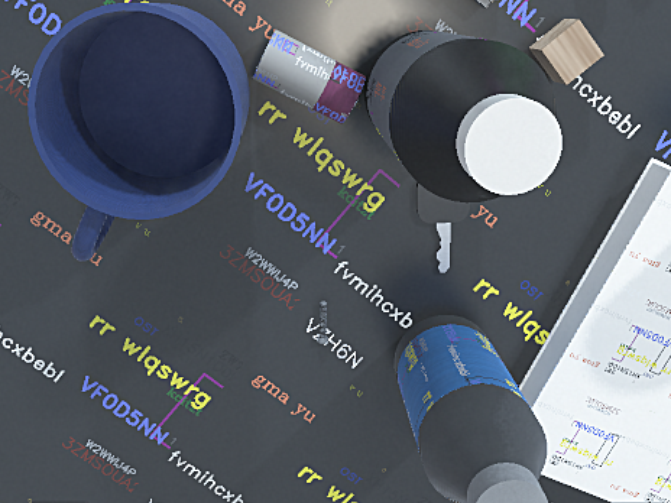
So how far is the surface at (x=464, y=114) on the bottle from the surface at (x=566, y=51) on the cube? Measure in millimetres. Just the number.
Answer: 155
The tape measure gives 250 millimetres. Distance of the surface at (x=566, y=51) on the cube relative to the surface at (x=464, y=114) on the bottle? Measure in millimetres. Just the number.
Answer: 250
